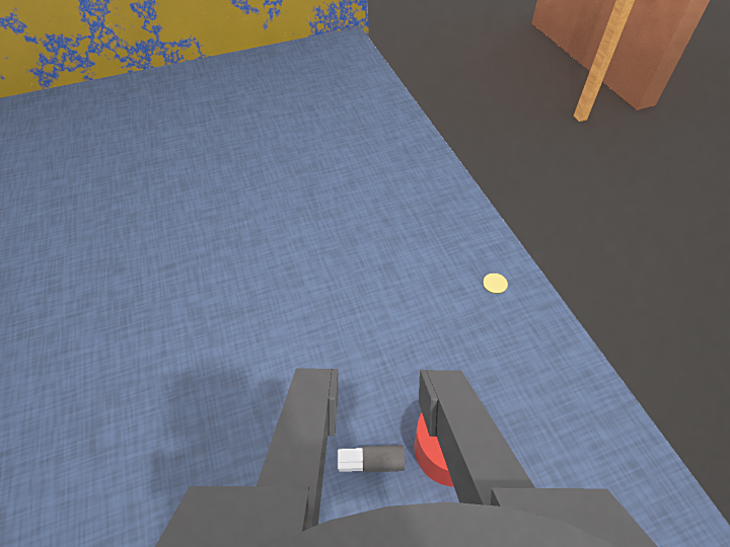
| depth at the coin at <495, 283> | 14.9 inches |
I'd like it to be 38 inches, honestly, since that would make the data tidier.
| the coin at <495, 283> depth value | 14.9 inches |
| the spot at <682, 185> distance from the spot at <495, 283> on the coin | 64.6 inches |
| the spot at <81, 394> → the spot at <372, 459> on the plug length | 8.2 inches |
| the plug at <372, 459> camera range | 11.3 inches |
